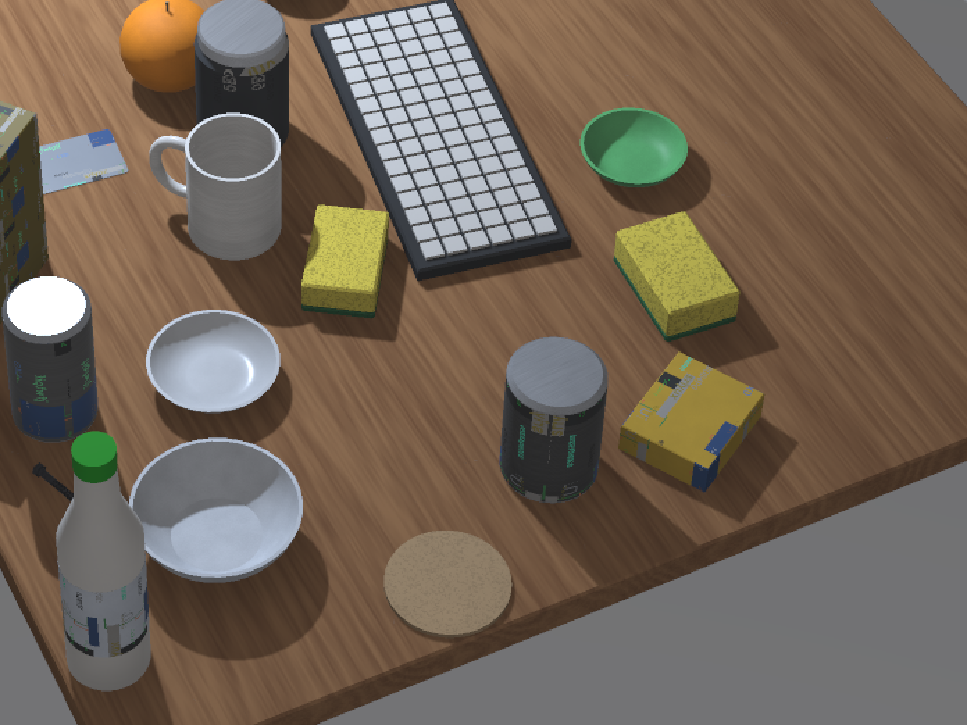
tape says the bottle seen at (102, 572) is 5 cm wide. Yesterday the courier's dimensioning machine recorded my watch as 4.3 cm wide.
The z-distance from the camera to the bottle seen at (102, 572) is 171 cm.
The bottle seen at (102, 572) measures 5 cm across.
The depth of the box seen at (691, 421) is 192 cm.
